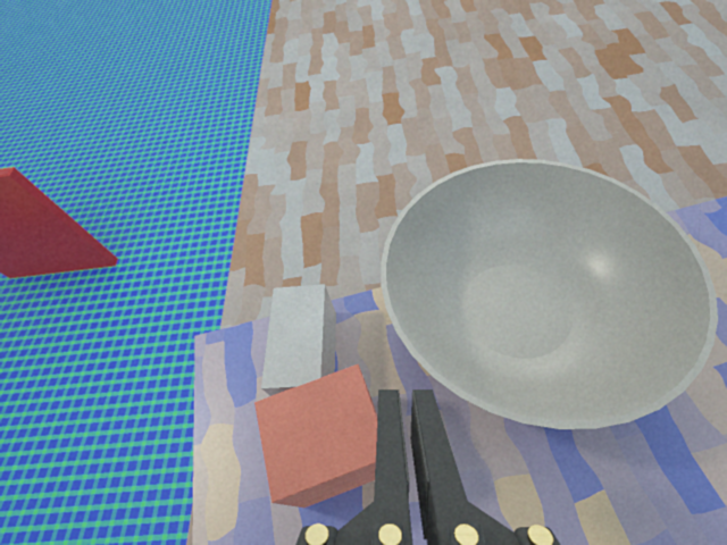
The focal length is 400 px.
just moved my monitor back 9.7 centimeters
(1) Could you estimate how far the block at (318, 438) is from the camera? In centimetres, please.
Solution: The block at (318, 438) sits about 17.6 centimeters away.
